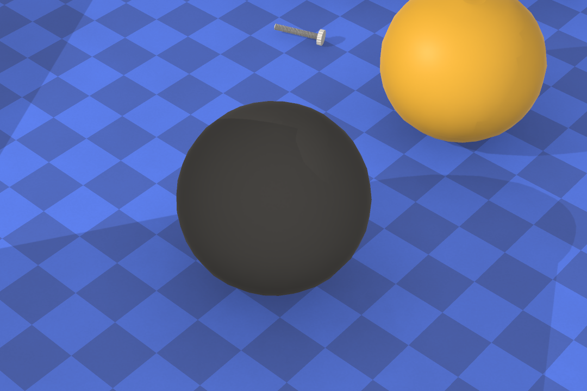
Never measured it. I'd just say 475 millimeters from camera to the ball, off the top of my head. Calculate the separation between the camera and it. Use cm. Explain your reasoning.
True span: about 6.4 cm
Endpoints: (204, 129), (342, 266)
Apparent span = sqrt((342 - 204)^2 + (266 - 129)^2) = 194 px
Focal length: about 1160 px
Distance from the camera = focal length * true span / apparent span = 1160 * 6.4 / 194 = 38.3 cm
